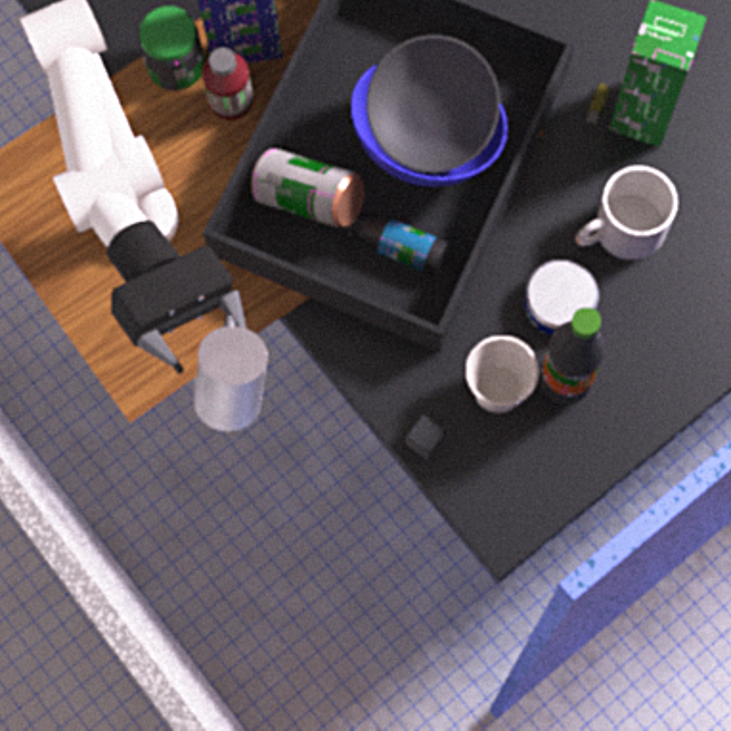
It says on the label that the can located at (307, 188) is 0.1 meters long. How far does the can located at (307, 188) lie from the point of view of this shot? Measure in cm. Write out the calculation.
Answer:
True size = 10.0 cm (your figure)
Edges: (252, 171), (360, 204)
Size in the image = √((360 − 252)² + (204 − 171)²) = 113 px
Focal length ≈ 1760 px
Distance from the camera = focal length × true size / size in the image = 1760 × 10.0 / 113 = 155.8 cm
